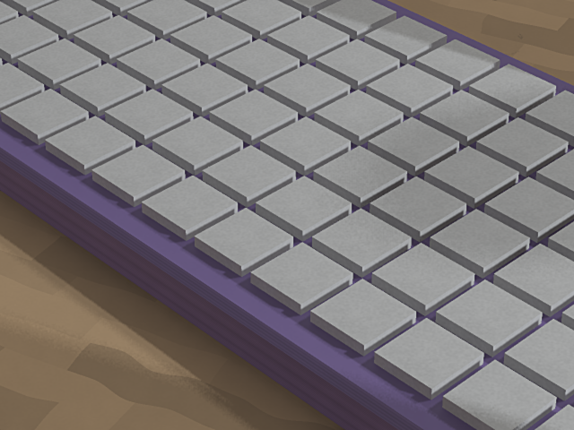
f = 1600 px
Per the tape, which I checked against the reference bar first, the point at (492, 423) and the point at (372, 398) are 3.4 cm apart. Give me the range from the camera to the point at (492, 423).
41.3 cm.
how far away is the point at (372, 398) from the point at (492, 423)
3.4 cm.
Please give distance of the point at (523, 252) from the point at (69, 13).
21 cm.
